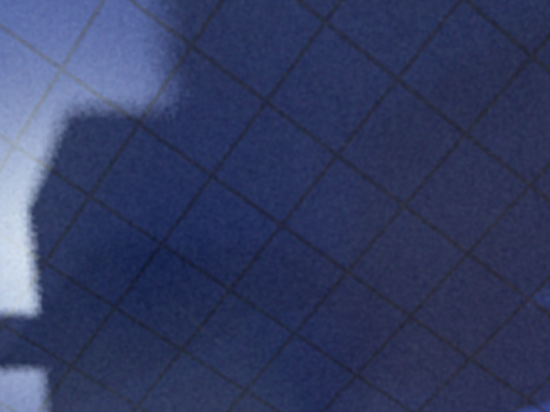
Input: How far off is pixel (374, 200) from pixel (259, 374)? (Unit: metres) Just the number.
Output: 0.046
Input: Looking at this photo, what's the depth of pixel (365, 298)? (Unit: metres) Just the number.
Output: 0.153
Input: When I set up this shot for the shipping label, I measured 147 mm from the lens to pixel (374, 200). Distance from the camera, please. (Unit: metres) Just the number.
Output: 0.147
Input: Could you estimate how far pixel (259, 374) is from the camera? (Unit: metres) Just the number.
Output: 0.155
